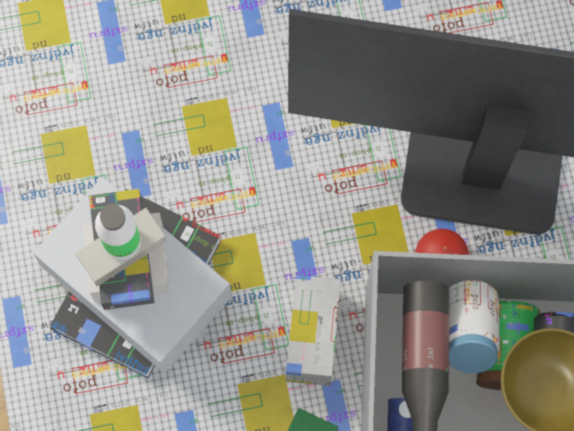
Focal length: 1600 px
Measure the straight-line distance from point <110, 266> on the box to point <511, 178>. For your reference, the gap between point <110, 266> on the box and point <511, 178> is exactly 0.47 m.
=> 0.47 m
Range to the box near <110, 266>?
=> 1.54 m
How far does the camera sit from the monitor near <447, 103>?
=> 1.56 m
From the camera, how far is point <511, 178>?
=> 1.74 m
